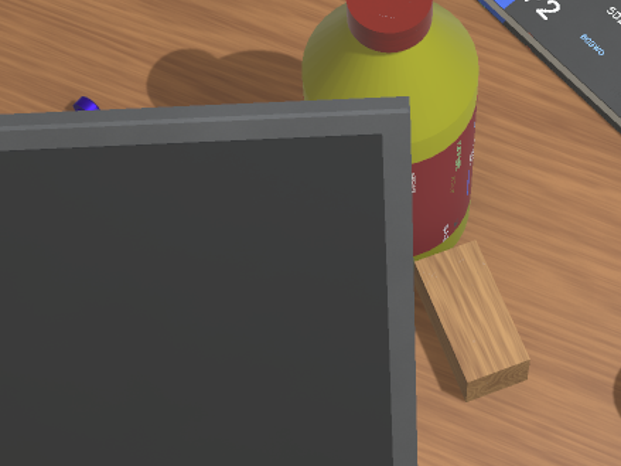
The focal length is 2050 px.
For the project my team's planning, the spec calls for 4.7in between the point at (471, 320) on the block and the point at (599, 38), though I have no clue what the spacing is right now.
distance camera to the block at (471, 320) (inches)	31.5
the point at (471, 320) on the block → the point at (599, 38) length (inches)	5.7
